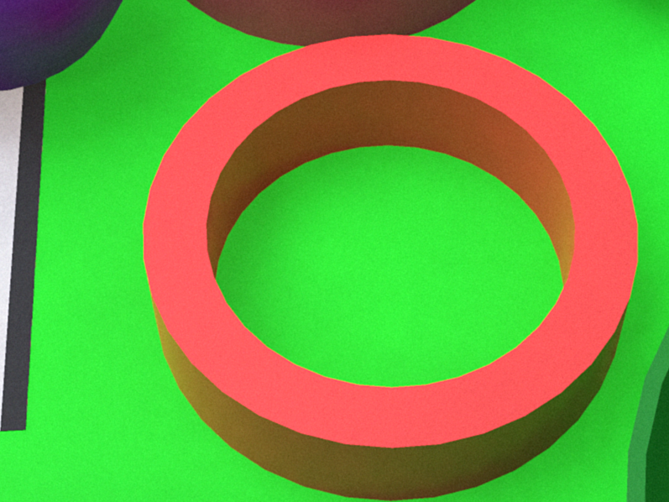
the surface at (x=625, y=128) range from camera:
387 millimeters
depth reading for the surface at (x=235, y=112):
361 millimeters
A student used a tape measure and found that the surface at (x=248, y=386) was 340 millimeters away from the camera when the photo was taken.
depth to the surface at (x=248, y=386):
340 millimeters
